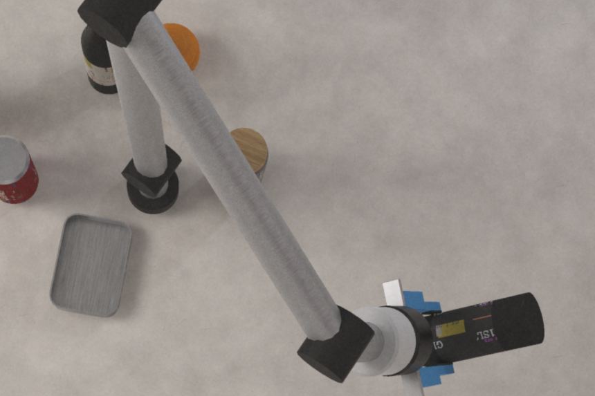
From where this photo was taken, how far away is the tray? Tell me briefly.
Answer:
Somewhere near 5.8 feet.
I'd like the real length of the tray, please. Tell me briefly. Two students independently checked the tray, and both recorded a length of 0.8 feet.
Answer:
0.8 feet, as you mentioned.
